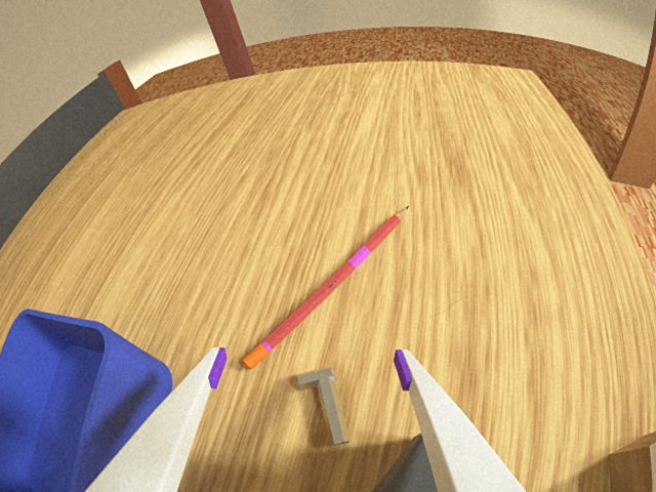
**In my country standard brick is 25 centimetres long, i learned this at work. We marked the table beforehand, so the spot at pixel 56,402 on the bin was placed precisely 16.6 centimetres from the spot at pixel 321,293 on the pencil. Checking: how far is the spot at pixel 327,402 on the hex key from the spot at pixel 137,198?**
It comes to 21.8 centimetres.

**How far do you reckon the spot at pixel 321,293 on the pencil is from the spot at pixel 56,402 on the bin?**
I get 16.6 centimetres.

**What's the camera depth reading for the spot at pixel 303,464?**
The camera is 9.2 centimetres from the spot at pixel 303,464.

